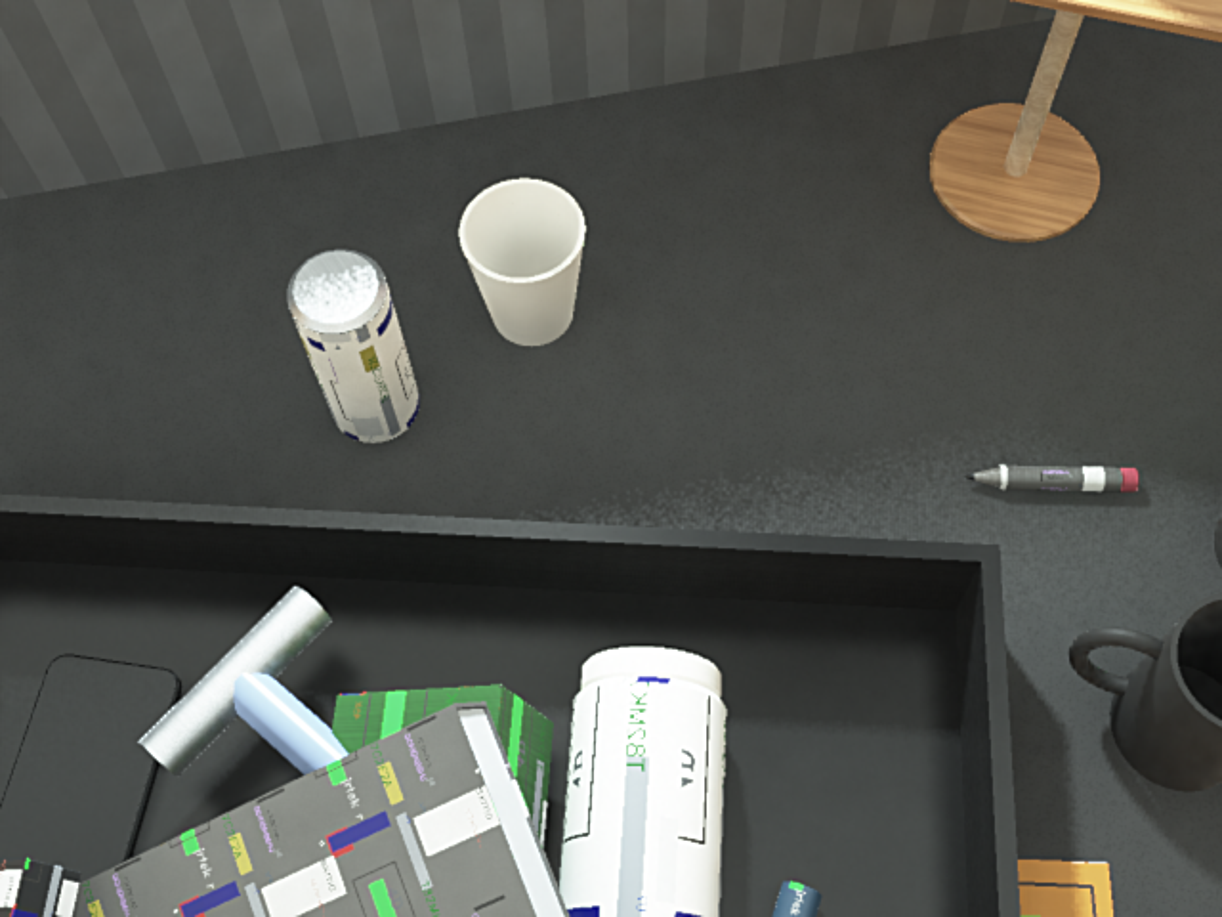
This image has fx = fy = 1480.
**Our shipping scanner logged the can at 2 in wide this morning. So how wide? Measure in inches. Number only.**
2

